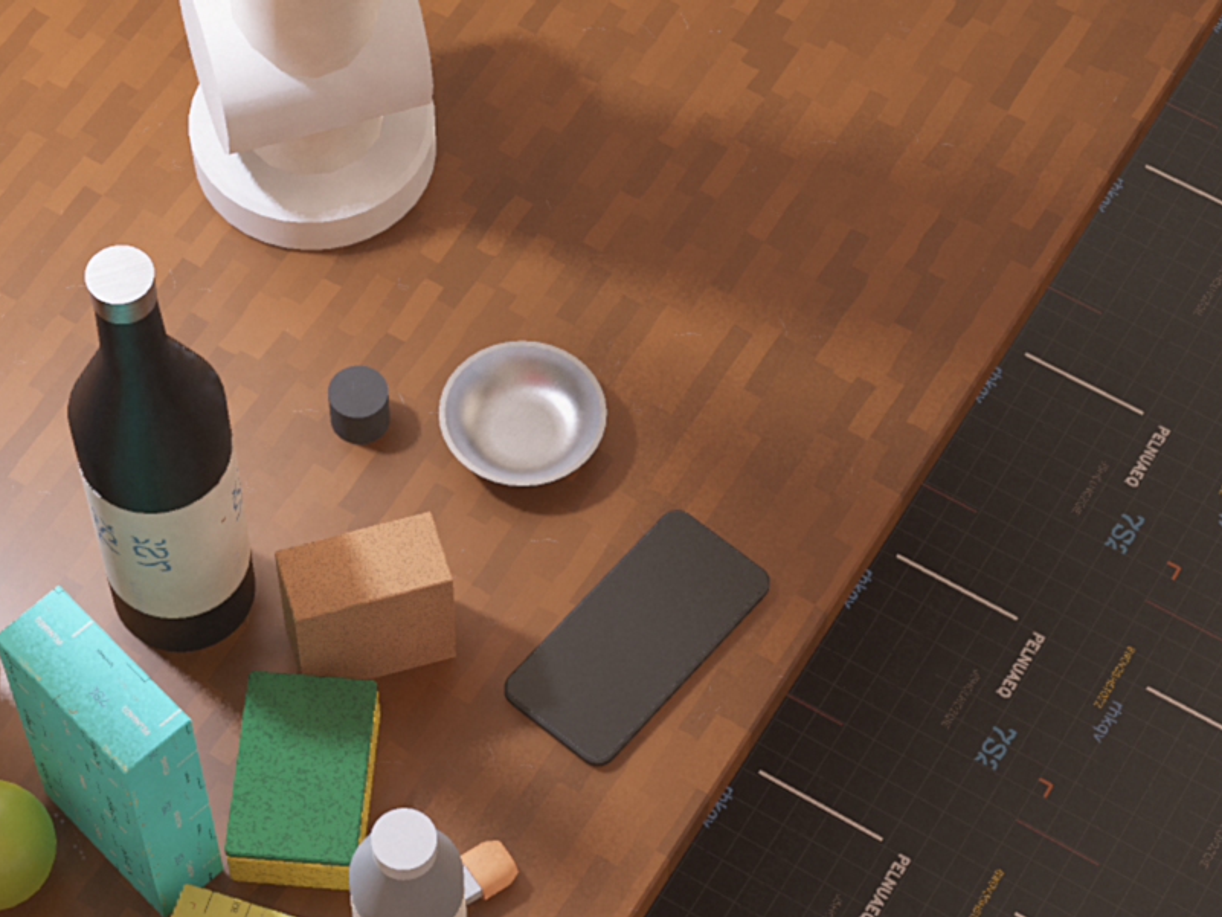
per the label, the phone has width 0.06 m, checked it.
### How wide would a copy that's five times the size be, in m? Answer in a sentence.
That comes to 0.3 m.

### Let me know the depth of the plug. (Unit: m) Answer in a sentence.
Seen from the camera, the plug lies at a depth of 1.31 m.

